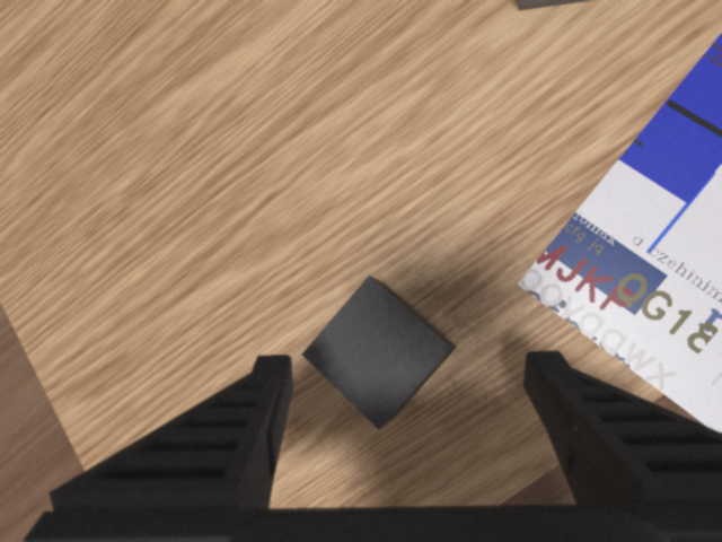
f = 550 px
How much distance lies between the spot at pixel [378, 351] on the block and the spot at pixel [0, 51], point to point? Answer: 22 cm
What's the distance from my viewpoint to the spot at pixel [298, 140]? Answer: 20.4 cm
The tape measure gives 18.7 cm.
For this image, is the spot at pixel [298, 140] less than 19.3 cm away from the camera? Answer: Yes
